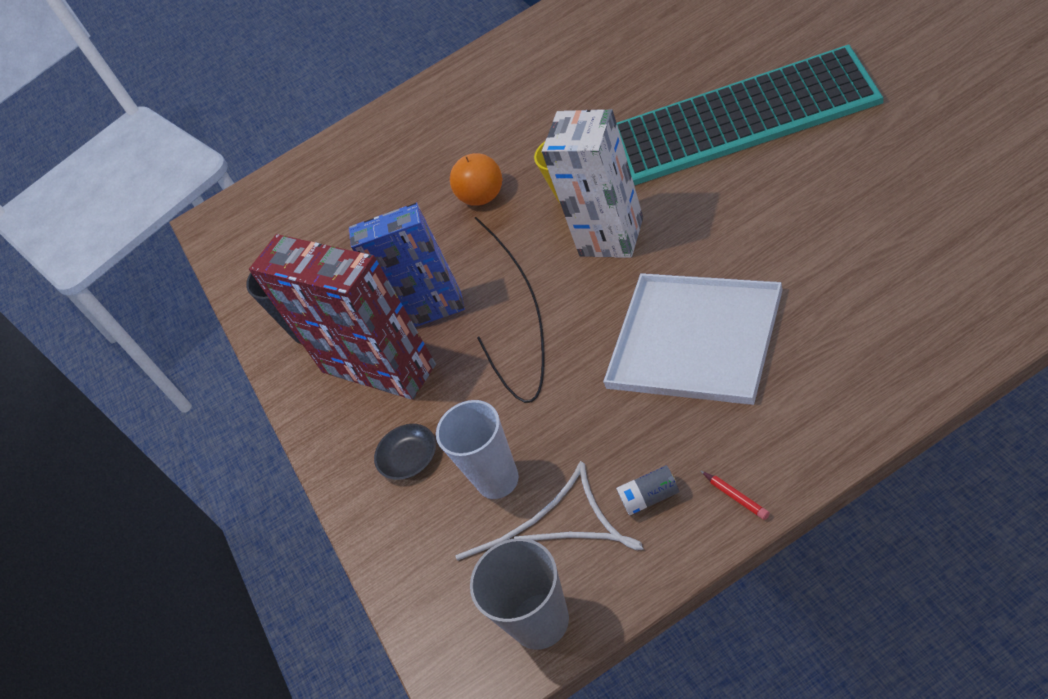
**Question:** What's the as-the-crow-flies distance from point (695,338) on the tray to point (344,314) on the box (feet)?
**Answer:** 1.4 feet.

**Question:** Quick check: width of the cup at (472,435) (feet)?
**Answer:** 0.2 feet.

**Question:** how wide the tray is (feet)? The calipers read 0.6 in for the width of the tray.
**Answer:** 0.6 in can't be right. It looks like about 0.6 feet.

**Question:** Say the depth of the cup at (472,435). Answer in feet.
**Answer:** 4.1 feet.

